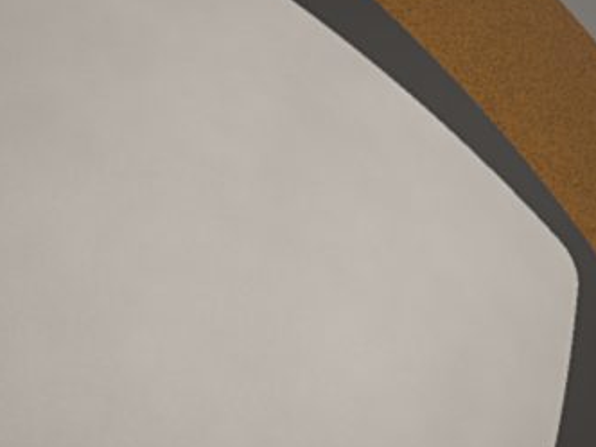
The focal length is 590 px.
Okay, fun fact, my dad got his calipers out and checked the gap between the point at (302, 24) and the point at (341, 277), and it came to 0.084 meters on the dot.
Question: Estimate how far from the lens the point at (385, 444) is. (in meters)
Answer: 0.115 meters.

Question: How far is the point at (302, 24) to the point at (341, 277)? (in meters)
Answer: 0.084 meters.

